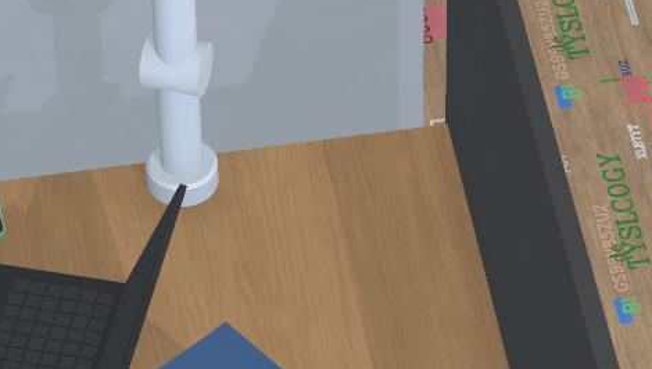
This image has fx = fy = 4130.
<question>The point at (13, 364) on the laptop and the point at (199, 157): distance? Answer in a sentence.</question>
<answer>From the point at (13, 364) on the laptop to the point at (199, 157) it is 0.33 meters.</answer>
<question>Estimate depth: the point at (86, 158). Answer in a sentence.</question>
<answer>The camera sees the point at (86, 158) at a depth of 4.96 meters.</answer>
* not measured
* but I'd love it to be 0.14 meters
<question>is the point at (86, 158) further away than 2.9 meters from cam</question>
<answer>Yes</answer>
